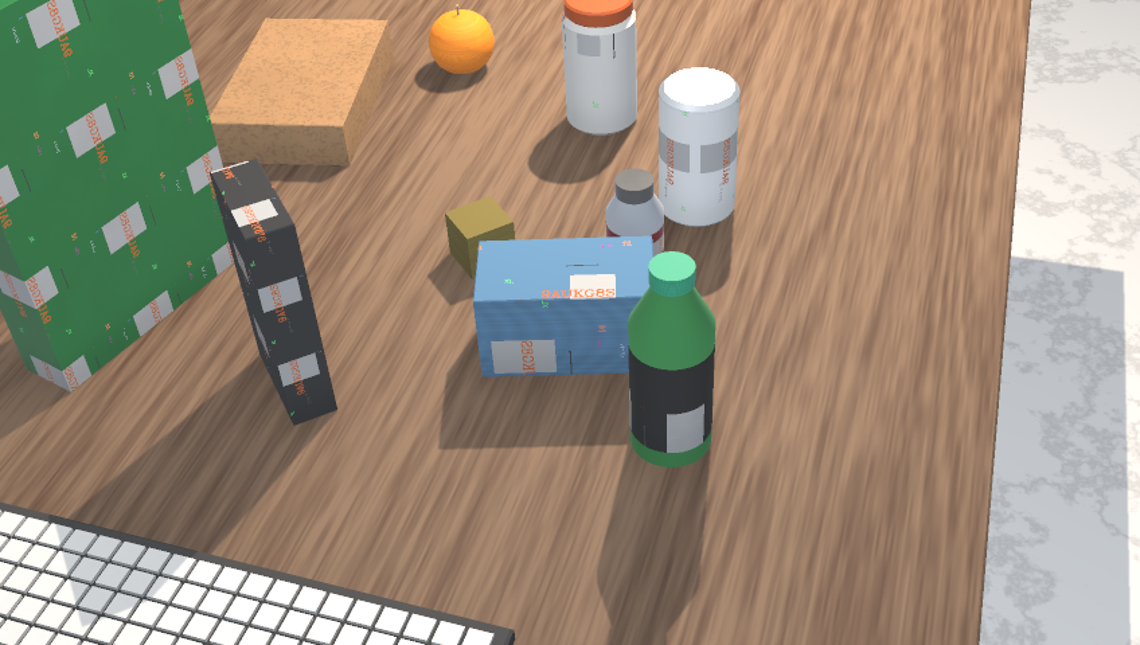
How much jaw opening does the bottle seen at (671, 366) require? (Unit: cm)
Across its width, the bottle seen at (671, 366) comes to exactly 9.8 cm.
9.8 cm
